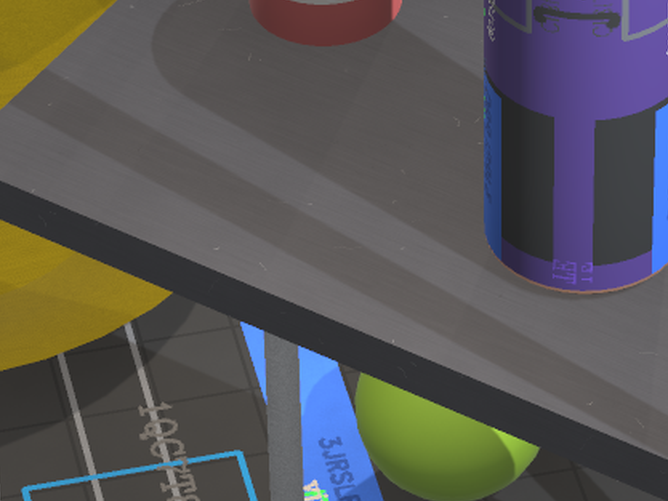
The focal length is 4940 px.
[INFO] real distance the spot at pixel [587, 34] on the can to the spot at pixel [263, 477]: 51 centimetres
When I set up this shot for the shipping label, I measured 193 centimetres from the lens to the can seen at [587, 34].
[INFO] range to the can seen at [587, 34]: 193 centimetres
